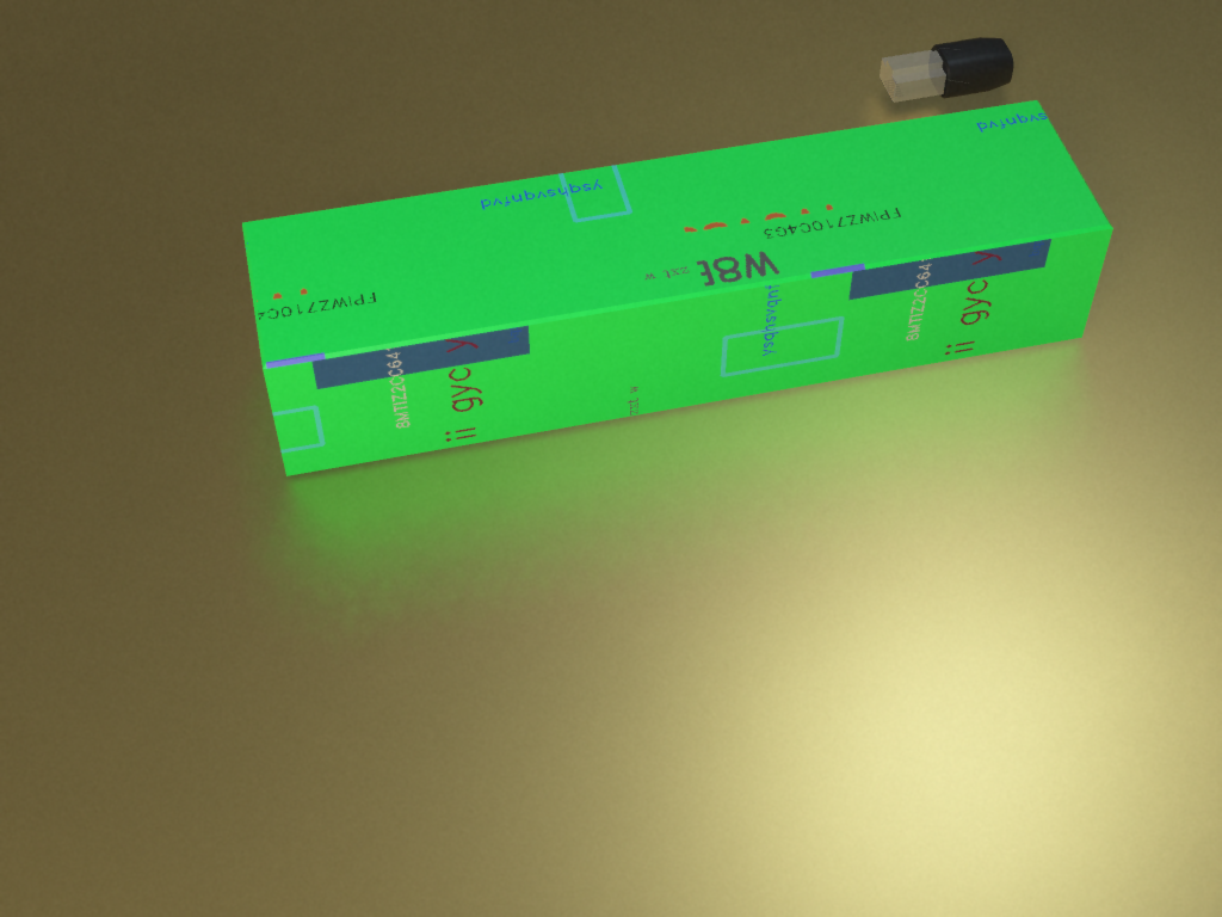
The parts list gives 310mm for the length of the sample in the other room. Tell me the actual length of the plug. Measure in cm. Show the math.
Distance ~ 50.6 cm
Opposite edges: (882, 81), (1012, 59)
Size in the image = sqrt((1012 - 882)**2 + (81 - 59)**2) = 132 px
Focal length ~ 1820 px
Actual size = distance * size in the image / focal length = 50.6 * 132 / 1820 = 3.7 cm
